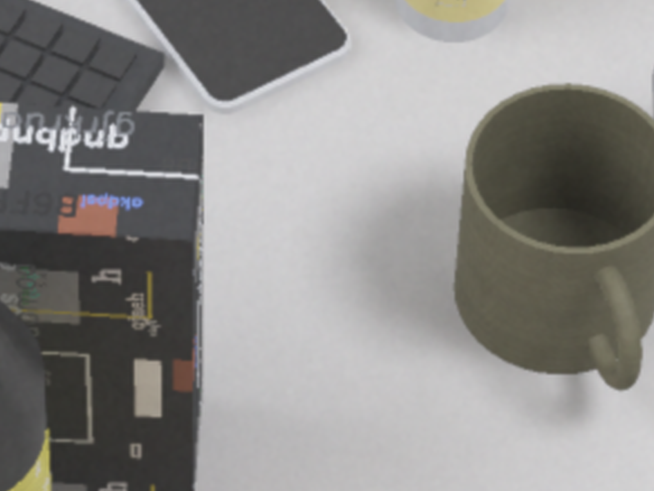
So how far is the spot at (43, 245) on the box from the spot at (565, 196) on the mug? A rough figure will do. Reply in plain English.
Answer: They're about 0.3 meters apart.
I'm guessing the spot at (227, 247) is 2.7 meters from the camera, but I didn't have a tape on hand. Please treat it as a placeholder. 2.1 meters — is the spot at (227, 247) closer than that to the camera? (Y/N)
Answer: Y
